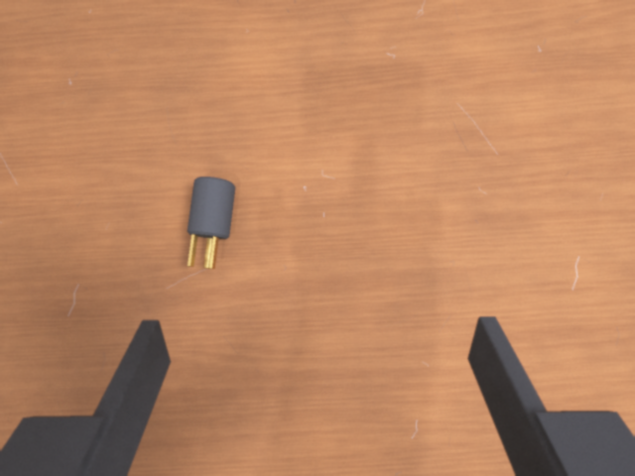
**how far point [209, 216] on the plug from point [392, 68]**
15.1 cm

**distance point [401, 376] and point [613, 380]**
12.4 cm

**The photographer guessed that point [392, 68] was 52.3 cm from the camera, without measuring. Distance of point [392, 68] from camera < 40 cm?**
yes

